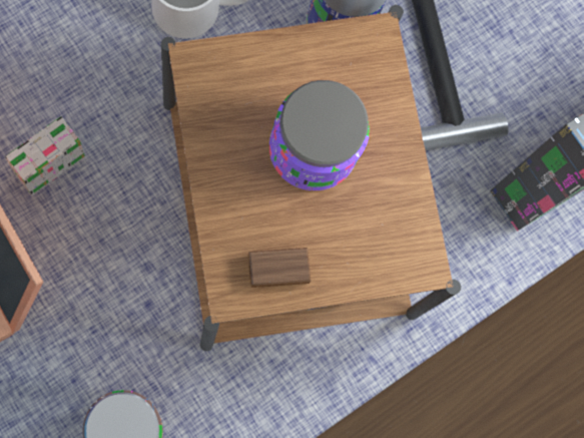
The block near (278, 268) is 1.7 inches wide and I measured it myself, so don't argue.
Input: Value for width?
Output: 1.7 inches.
